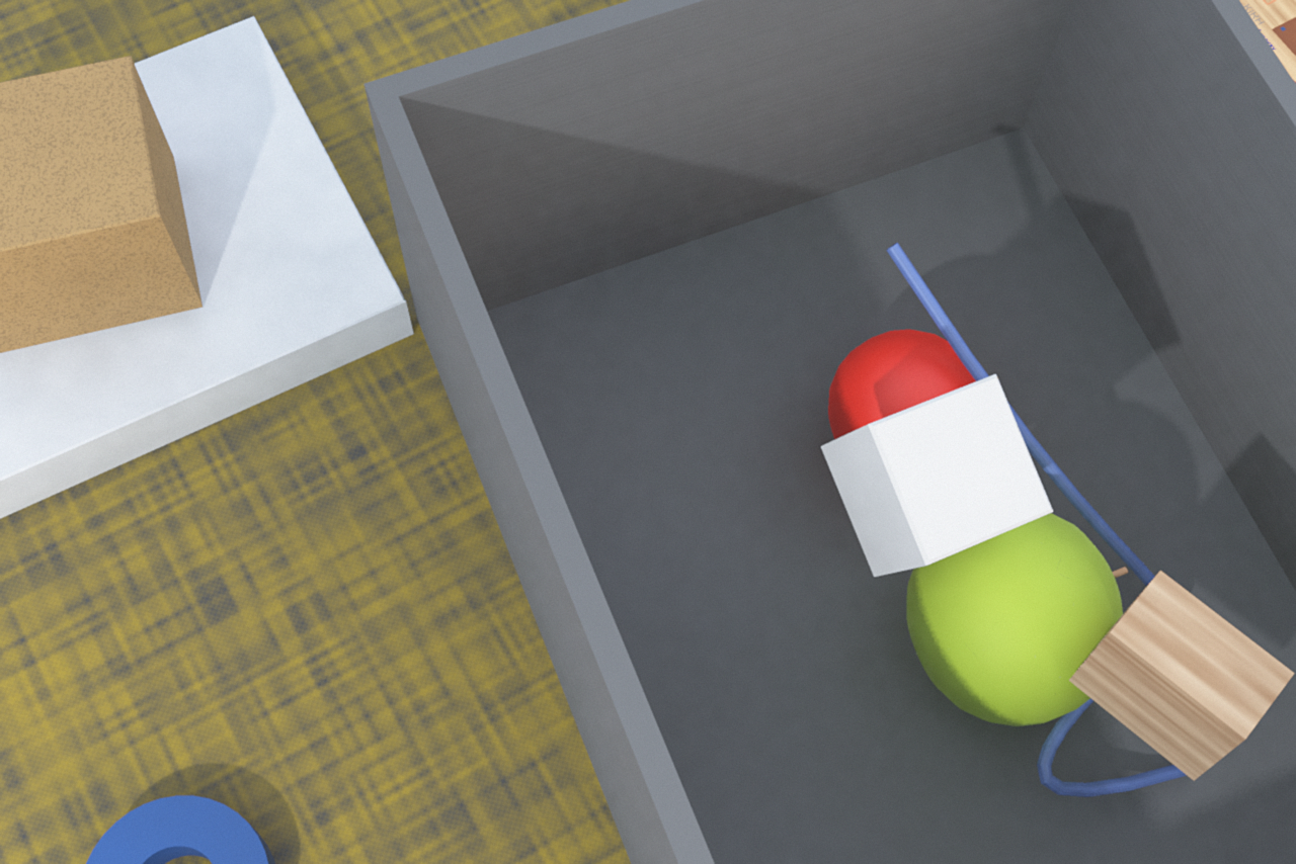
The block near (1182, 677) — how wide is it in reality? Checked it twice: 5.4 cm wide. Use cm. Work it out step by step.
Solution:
Actual size = 5.4 cm, as given
So the width is 5.4 cm.
